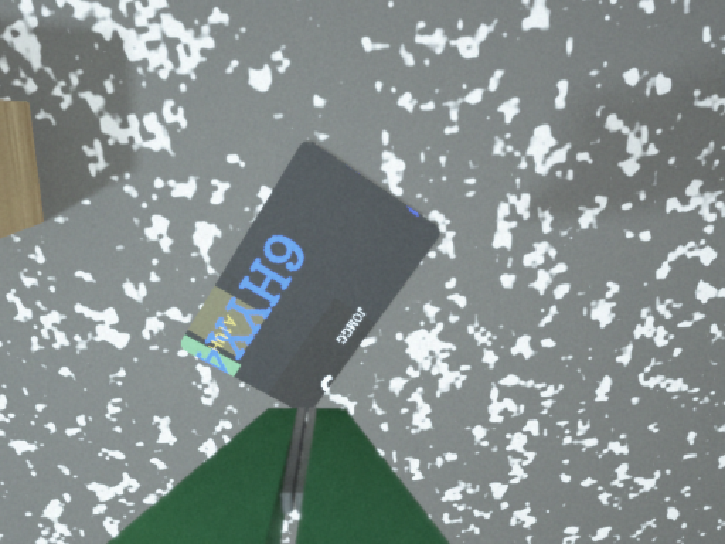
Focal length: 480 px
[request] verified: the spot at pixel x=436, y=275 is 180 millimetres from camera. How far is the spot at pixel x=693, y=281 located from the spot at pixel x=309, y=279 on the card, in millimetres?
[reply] 147
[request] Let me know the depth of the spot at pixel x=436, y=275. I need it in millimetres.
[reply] 180
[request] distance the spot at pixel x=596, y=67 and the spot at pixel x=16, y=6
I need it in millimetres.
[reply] 185
